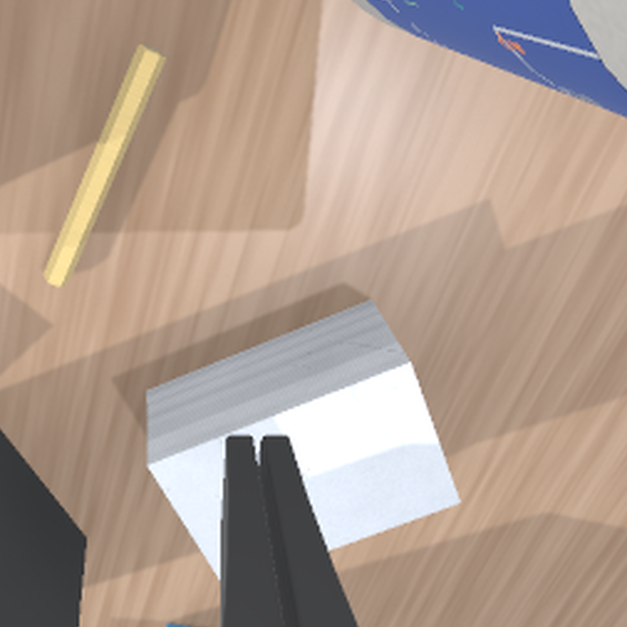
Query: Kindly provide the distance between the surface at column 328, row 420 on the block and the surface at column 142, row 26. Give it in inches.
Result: 3.4in
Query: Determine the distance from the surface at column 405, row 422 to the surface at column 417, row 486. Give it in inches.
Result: 0.8in
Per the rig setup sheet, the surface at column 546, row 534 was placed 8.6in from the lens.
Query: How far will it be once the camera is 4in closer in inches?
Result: 4.6in
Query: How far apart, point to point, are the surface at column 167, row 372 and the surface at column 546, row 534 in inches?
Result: 5in
